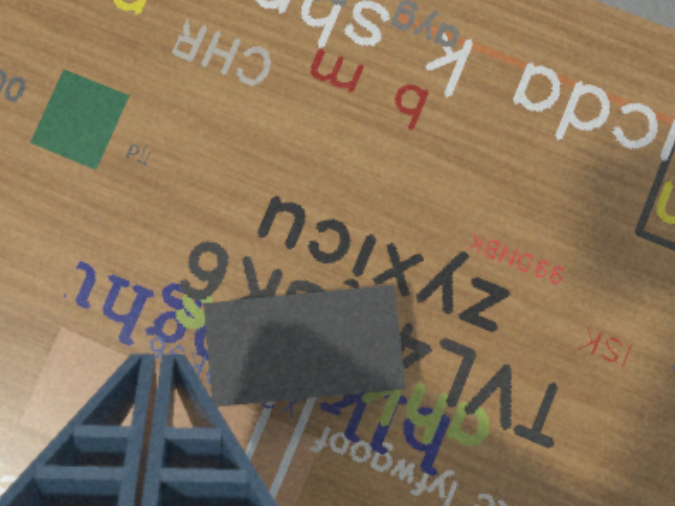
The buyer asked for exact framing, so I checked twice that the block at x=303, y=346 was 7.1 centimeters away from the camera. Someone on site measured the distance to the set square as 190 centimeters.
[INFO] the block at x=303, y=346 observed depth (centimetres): 7.1
